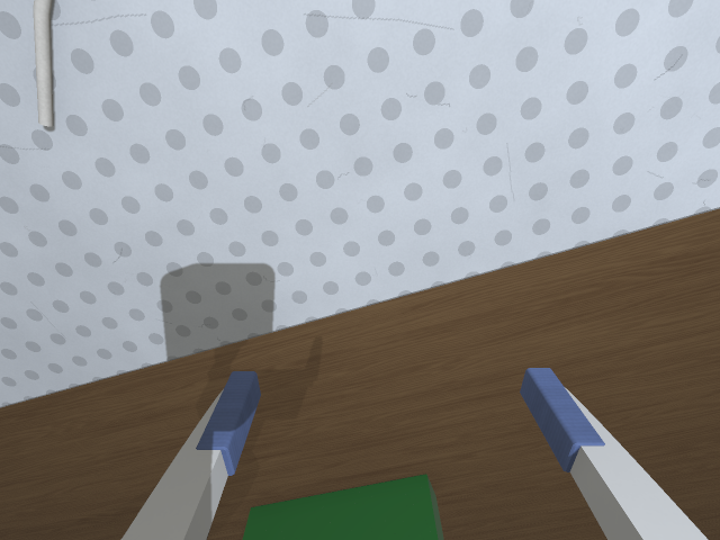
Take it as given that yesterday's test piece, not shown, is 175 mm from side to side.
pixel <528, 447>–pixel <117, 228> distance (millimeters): 1400
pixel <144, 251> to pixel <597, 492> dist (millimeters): 165
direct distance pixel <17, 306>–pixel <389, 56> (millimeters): 182
